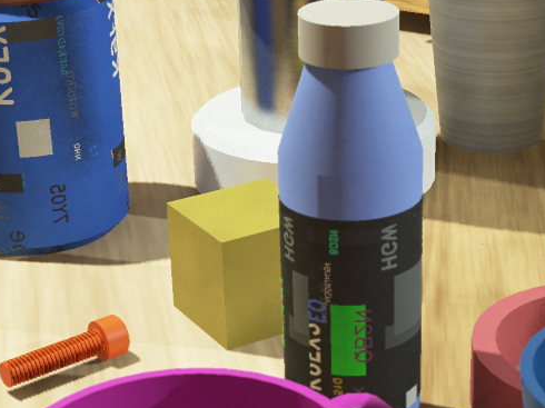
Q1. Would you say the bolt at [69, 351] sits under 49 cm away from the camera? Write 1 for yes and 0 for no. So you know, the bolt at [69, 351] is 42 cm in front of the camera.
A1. 1

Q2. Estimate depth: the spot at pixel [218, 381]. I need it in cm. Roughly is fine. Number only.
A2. 29

